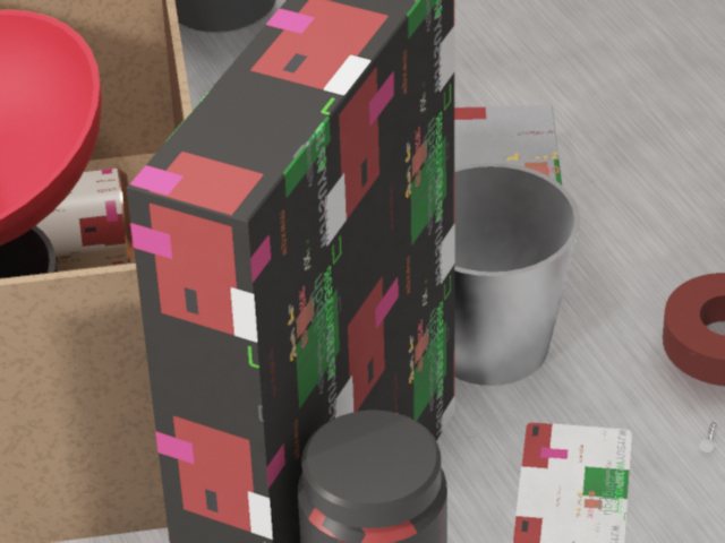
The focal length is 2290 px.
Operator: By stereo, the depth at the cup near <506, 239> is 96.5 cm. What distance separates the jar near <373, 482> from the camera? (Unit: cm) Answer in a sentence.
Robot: That's 75.4 cm.
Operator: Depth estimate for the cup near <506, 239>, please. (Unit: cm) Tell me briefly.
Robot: 96.5 cm from the camera.
